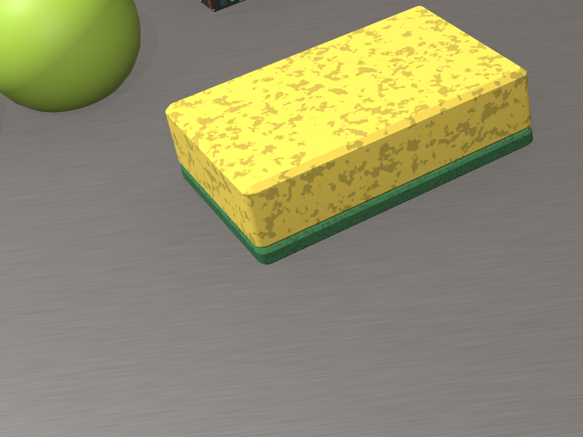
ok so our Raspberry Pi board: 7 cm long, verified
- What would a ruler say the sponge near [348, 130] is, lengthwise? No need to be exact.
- 12 cm.
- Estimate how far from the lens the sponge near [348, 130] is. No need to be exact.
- 41 cm.
